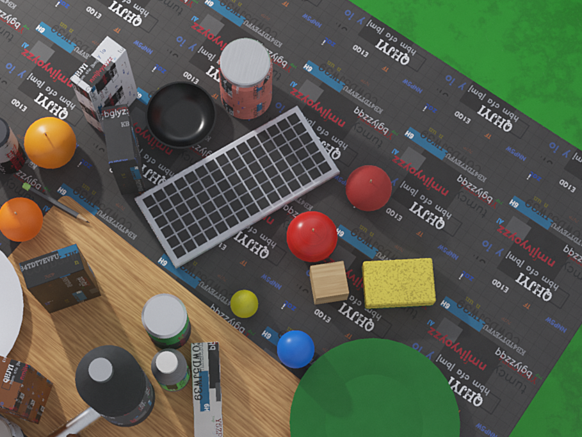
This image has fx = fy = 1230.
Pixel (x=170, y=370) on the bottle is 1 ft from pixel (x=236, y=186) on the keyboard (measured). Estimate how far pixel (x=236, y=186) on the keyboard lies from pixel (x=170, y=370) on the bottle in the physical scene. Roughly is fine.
1 ft

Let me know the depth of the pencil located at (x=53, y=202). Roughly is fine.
roughly 6 ft

